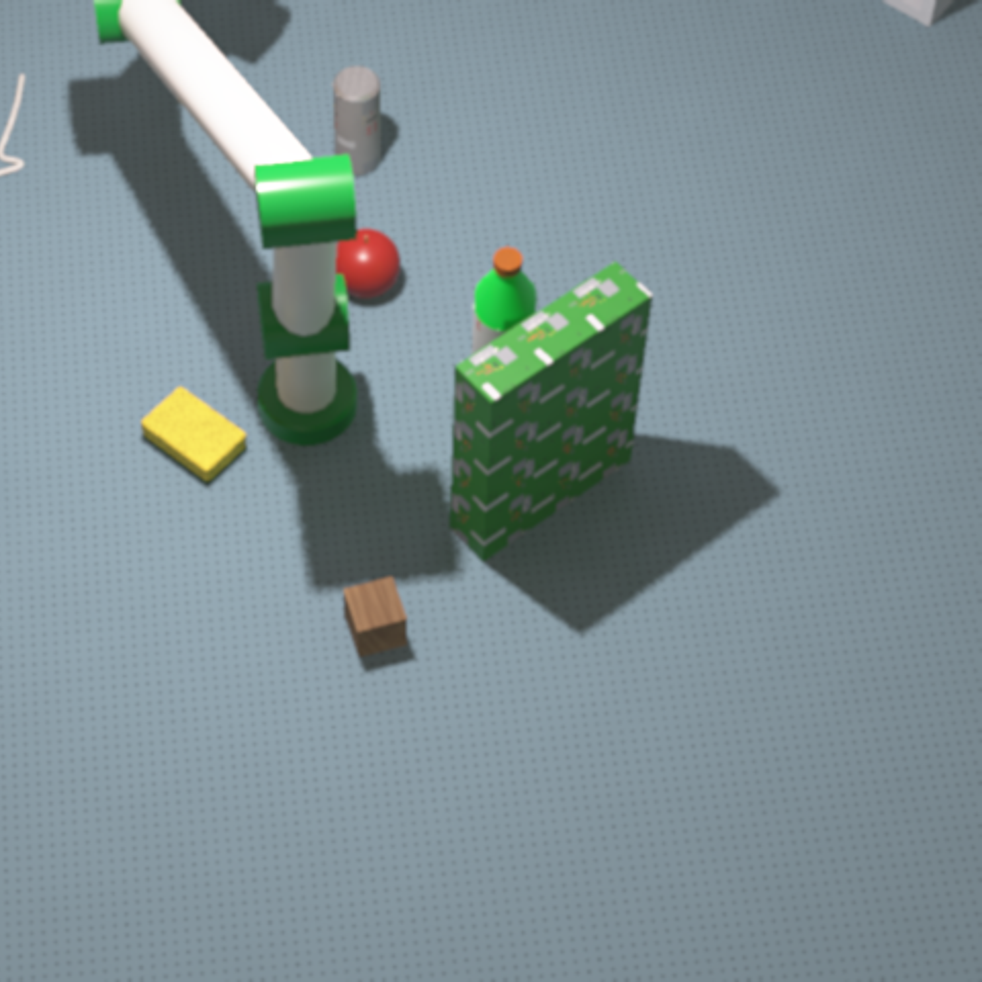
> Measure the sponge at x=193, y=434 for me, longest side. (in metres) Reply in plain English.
Approximately 0.1m.
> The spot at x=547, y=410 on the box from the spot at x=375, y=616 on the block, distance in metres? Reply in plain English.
Approximately 0.27m.
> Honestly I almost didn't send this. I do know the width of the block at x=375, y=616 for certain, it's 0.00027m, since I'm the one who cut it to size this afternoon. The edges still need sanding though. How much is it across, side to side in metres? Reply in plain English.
I think there's been a mix-up: it looks like 0.06m, not 0.00027m.
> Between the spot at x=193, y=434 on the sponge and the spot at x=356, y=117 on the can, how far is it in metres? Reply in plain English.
The distance is about 0.42m.
